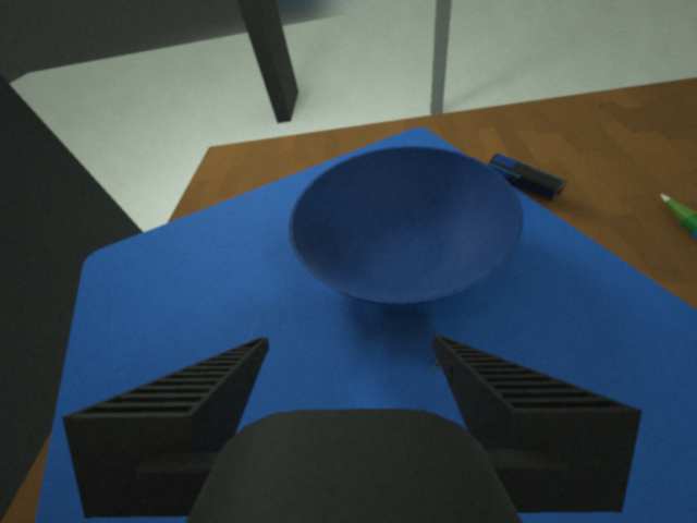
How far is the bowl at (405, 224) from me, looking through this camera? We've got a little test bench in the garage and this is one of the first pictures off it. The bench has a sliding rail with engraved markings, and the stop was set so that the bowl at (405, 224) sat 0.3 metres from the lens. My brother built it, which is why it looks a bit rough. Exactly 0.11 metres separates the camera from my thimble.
0.3 metres
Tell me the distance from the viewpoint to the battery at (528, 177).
0.298 metres
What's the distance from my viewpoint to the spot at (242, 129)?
2.13 metres
